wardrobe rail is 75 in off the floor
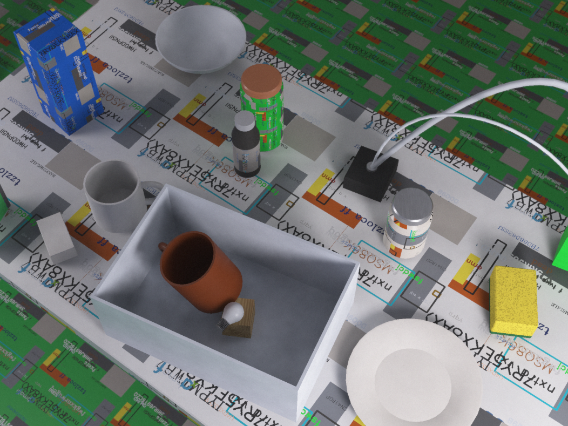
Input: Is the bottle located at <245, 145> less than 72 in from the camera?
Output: yes
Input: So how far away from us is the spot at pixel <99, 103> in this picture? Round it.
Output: 55 in
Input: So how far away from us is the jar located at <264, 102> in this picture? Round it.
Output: 49 in
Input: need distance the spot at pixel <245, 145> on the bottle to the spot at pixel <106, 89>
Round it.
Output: 13 in
